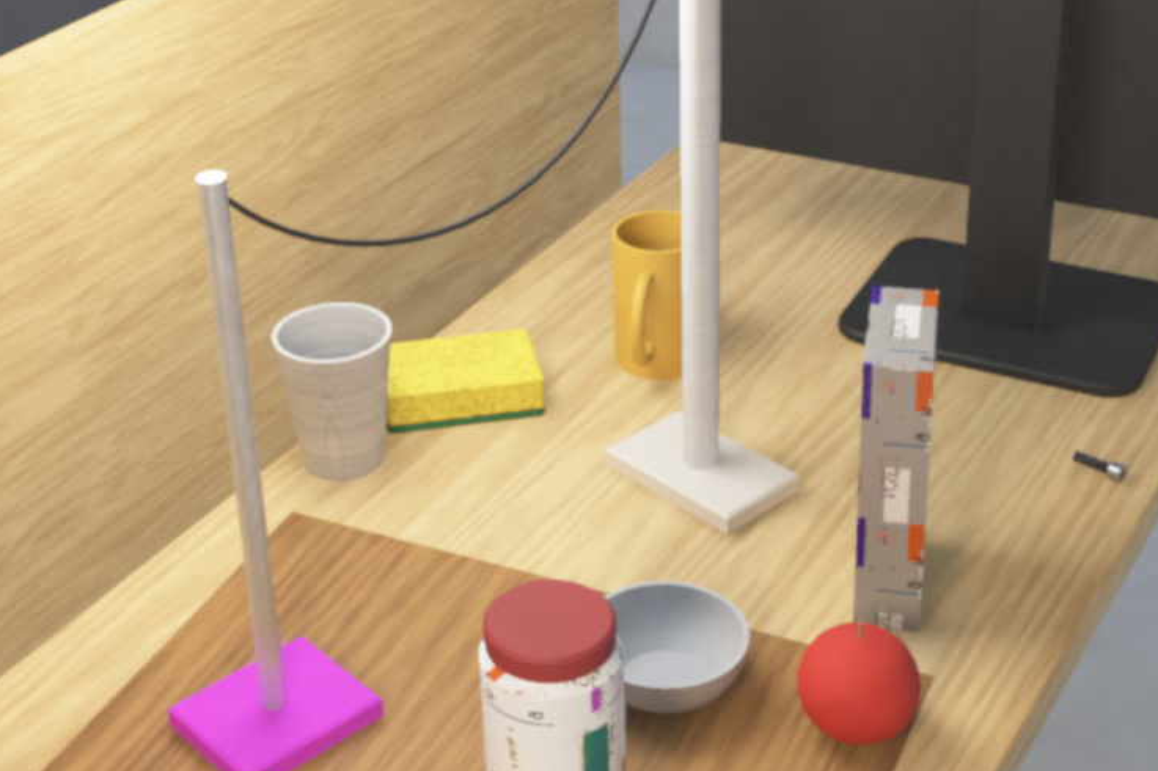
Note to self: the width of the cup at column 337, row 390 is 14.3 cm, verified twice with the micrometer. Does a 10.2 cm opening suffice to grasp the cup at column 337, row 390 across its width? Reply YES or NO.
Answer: NO
